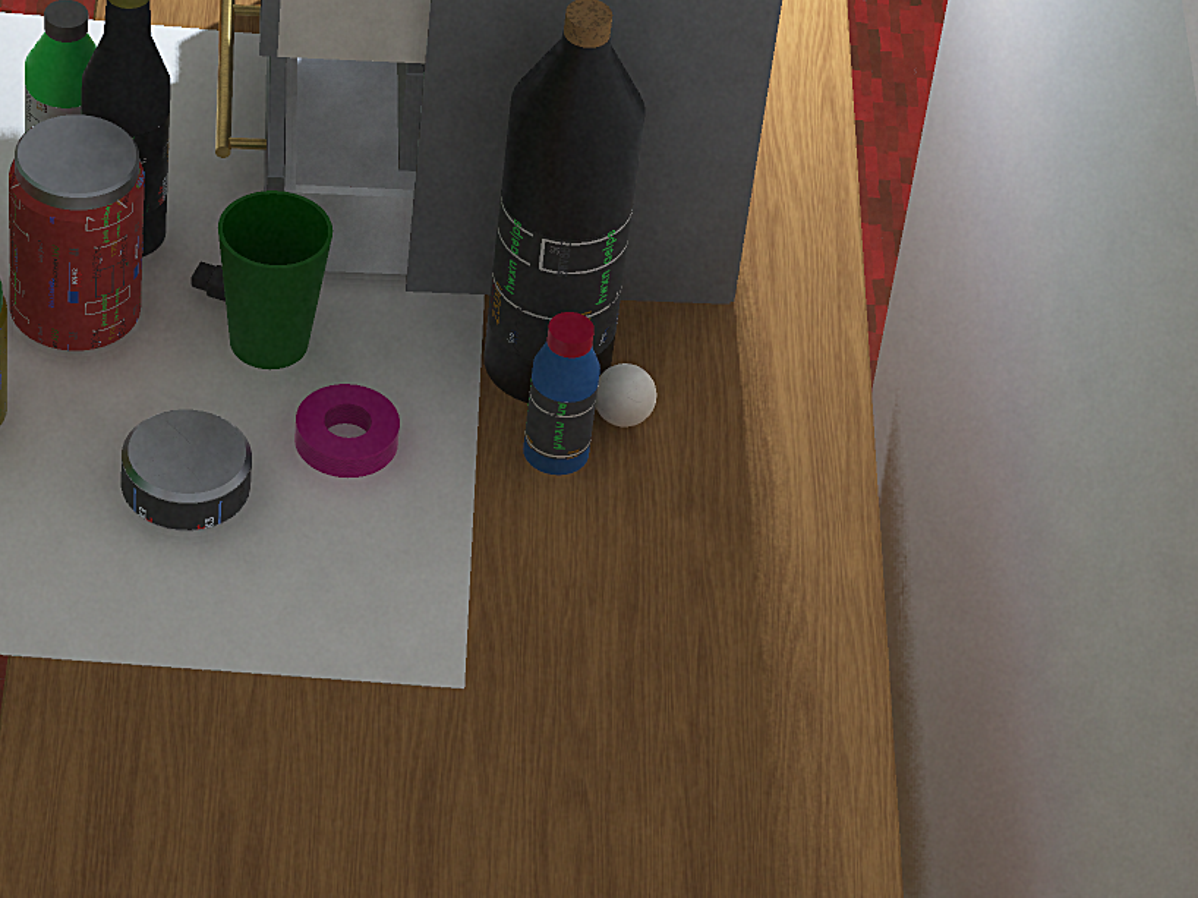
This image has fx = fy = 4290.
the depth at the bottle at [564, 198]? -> about 2.79 metres
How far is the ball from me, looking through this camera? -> about 2.89 metres
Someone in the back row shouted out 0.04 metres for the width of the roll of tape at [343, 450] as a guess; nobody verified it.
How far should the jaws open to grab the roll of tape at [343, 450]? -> about 0.07 metres
